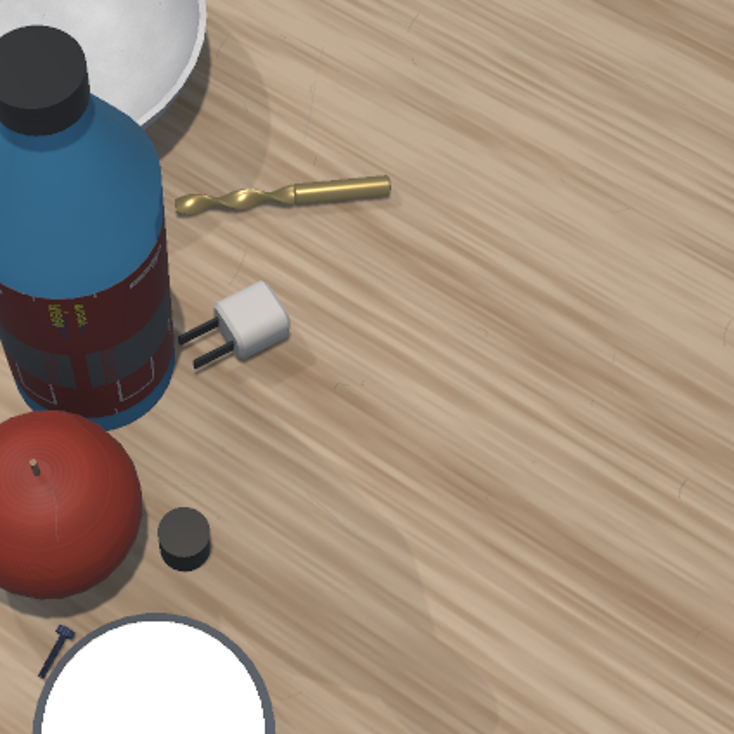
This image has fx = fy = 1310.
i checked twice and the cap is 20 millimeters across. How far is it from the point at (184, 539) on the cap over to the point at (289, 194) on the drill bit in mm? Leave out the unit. 172
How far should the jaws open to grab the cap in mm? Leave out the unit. 20
